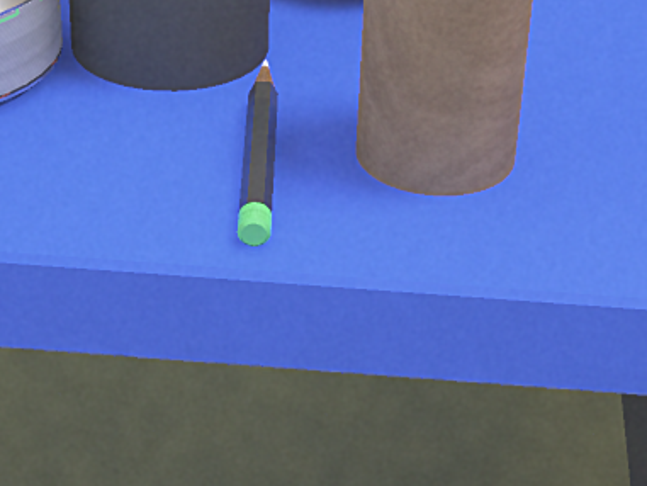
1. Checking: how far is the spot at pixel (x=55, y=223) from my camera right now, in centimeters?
45.6 cm
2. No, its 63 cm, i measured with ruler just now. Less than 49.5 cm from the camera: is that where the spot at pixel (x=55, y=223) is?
no
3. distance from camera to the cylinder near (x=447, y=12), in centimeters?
61.4 cm
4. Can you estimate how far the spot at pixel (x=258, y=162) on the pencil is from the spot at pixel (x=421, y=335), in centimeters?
9 cm
